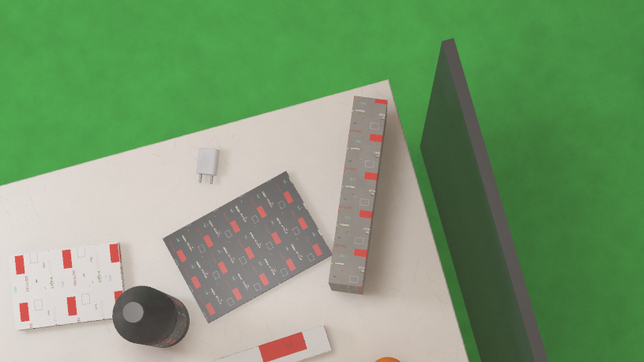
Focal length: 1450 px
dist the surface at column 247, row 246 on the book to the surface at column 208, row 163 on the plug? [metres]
~0.16 metres
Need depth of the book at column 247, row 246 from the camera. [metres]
~2.42 metres
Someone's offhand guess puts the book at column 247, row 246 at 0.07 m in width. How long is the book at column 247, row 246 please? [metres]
~0.24 metres
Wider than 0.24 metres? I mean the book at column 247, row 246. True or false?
False
